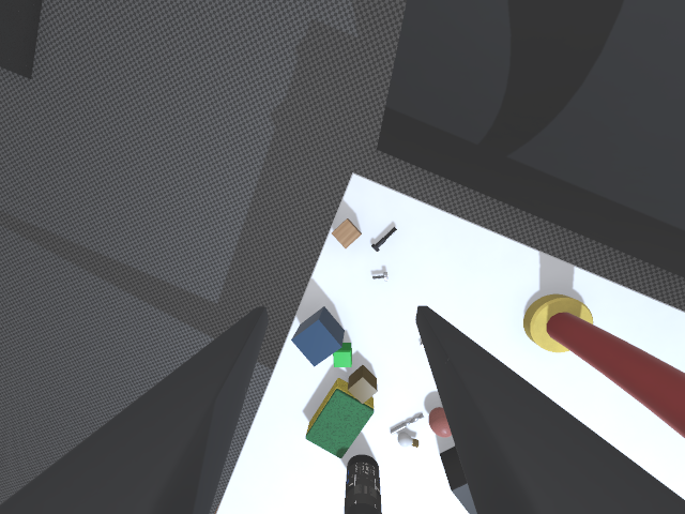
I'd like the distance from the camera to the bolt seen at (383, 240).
Roughly 0.388 meters.
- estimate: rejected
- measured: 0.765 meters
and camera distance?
0.765 meters.
